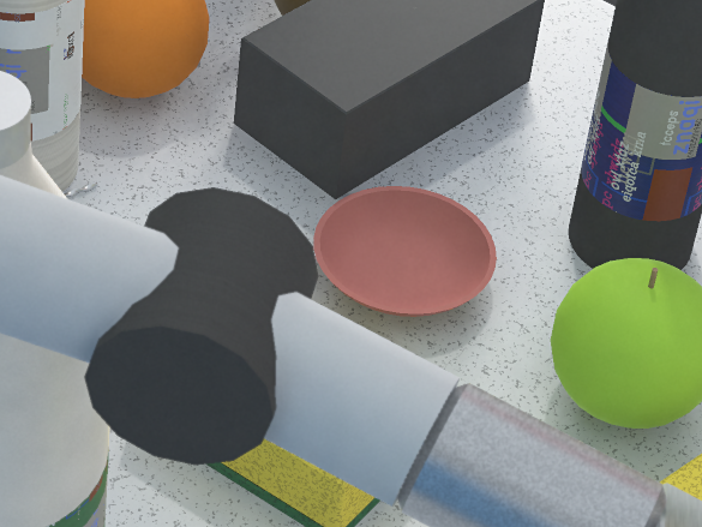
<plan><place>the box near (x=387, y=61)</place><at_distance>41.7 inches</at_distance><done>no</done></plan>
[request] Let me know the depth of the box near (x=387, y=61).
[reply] I'd estimate 48.2 inches.
